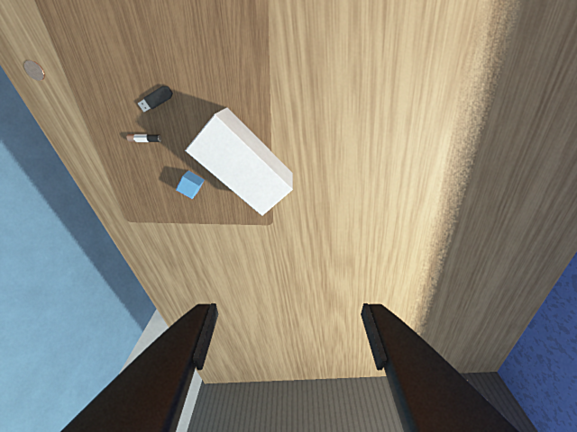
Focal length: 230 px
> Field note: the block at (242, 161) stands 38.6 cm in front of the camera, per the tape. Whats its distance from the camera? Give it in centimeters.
That's 38.6 cm.
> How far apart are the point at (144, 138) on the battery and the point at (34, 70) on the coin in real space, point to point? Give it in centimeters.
It comes to 19.2 cm.
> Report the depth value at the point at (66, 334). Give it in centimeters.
The depth is 86.5 cm.
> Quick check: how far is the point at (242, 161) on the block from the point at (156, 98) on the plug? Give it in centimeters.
I get 19 cm.
